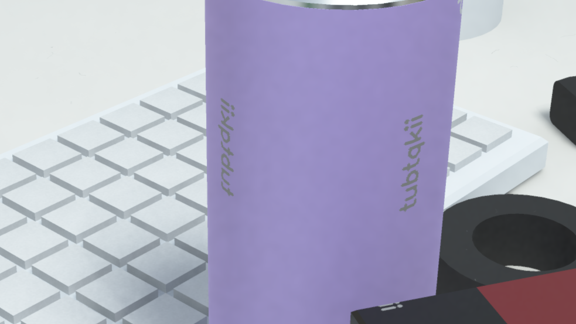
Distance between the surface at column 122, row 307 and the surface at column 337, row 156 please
~0.116 meters
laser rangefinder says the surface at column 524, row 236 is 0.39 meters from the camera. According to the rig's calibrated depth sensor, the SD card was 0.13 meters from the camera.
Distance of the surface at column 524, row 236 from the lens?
0.39 meters
